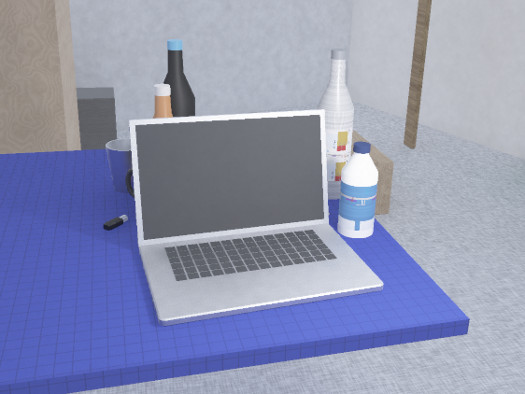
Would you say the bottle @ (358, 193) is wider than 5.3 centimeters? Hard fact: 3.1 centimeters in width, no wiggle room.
no
